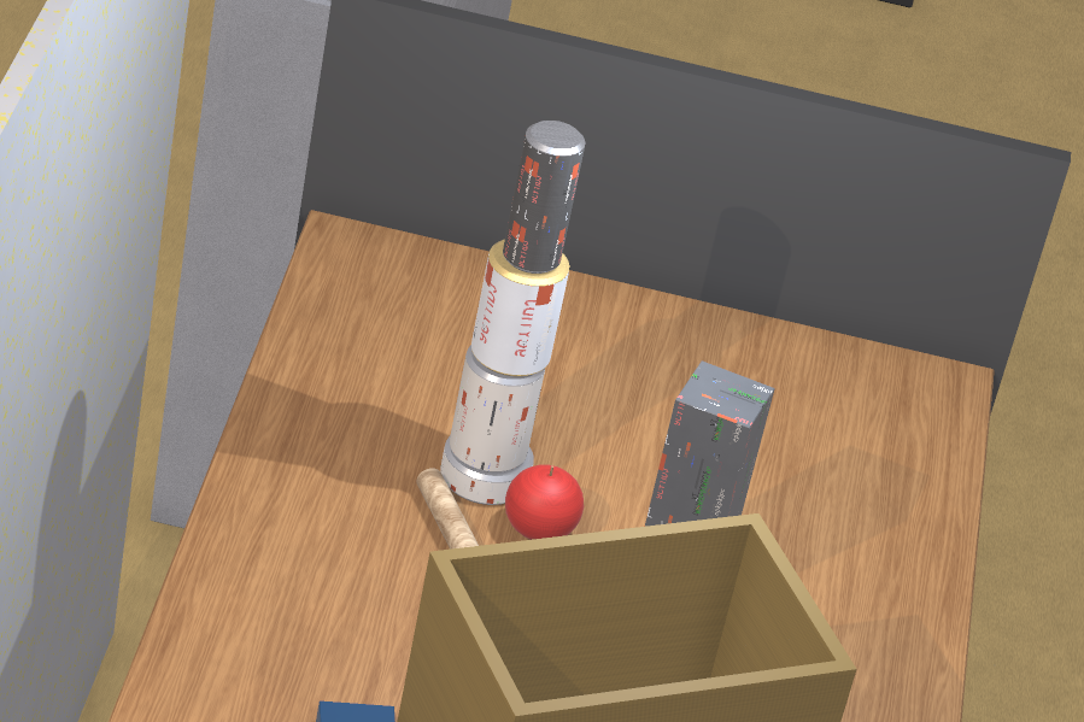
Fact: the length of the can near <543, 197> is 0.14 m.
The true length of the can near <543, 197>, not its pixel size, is 0.14 m.
